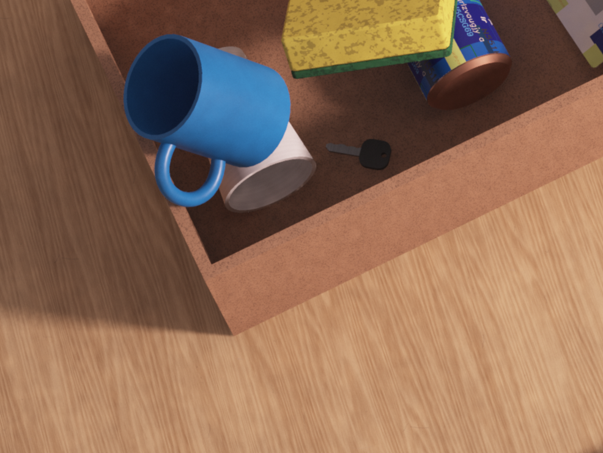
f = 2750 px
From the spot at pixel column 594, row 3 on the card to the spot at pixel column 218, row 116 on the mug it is 0.32 m.
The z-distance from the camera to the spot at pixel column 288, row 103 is 1.85 m.
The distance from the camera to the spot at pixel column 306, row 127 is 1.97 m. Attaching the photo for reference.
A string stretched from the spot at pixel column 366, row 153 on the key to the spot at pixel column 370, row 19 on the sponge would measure 0.13 m.
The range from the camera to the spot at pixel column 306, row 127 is 1.97 m.
